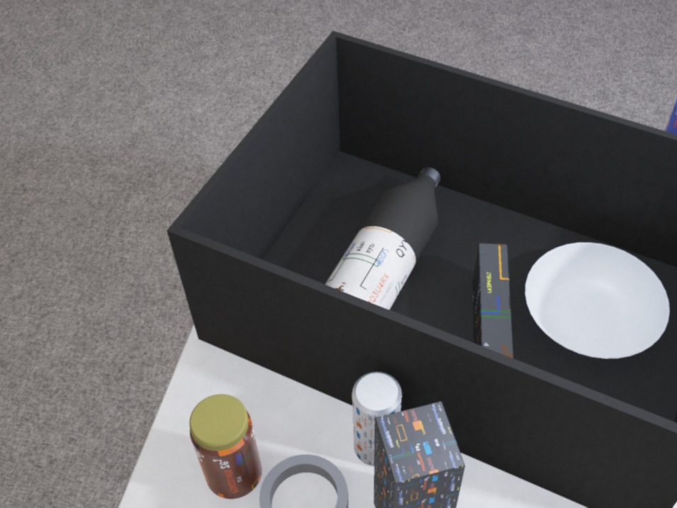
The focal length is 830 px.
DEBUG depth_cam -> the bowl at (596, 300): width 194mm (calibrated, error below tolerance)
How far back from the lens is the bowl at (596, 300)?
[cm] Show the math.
True size ≈ 19.4 cm (from the question)
Opposite edges: (528, 273), (664, 328)
Size in pixels = √((664 - 528)² + (328 - 273)²) = 147 px
Depth = focal length × true size / size in pixels = 830 × 19.4 / 147 = 109.5 cm
